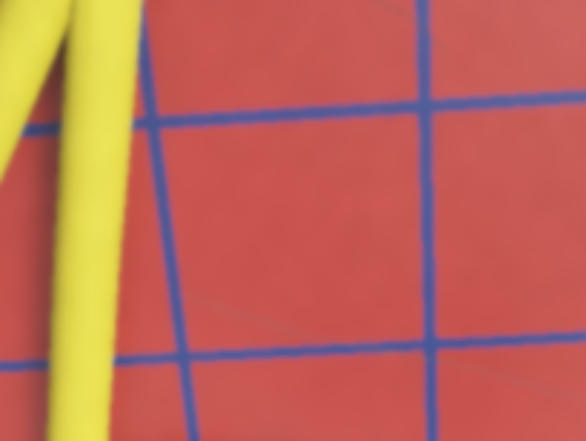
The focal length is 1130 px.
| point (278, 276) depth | 4.3 inches |
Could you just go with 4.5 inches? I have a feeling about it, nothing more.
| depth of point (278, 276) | 4.3 inches |
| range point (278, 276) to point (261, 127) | 0.6 inches |
